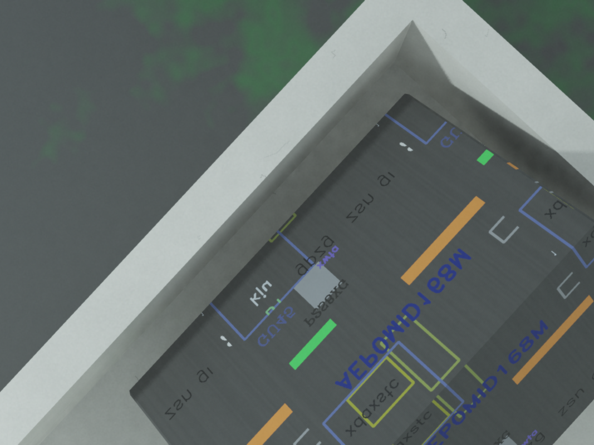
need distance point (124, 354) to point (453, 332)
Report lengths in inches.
5.4 inches.
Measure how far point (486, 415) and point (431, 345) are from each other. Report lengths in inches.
1.1 inches.
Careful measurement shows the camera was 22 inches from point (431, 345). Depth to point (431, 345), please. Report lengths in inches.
22 inches.
